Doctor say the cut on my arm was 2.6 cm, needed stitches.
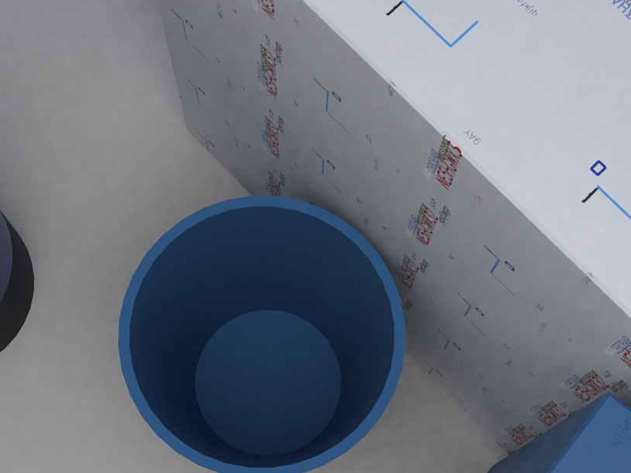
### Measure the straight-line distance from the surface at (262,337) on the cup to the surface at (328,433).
5 cm

